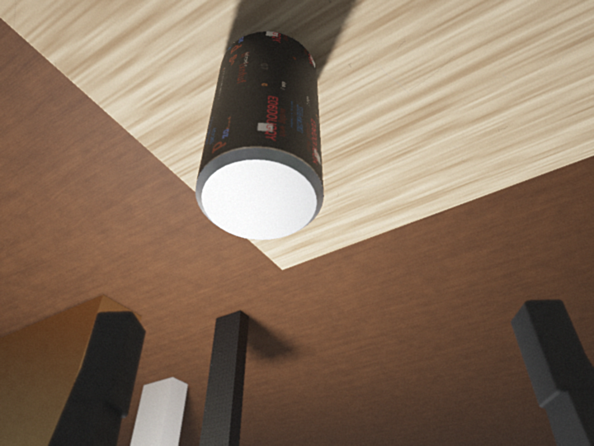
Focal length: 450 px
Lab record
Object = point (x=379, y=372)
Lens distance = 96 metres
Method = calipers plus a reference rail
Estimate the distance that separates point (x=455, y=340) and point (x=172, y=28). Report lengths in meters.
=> About 2.274 metres
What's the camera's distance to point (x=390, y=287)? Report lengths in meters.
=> About 1.885 metres
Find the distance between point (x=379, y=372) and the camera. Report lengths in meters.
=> 96 metres can't be right. It looks like about 2.556 metres.
